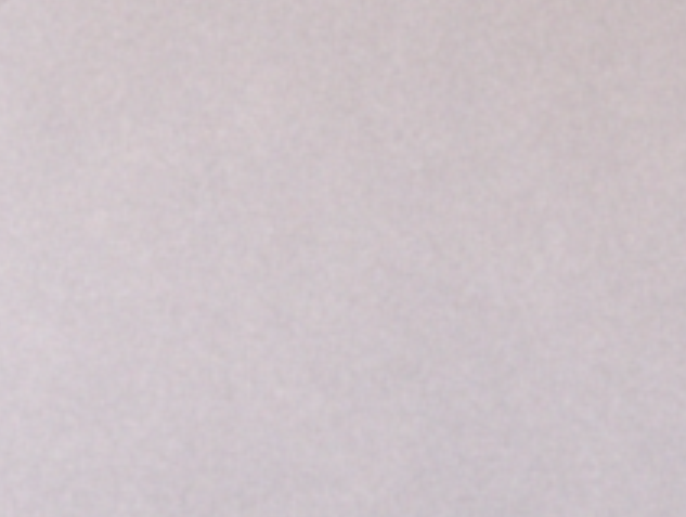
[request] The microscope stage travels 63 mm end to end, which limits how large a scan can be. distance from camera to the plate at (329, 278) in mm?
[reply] 134 mm
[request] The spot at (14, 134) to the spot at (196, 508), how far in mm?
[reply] 63 mm
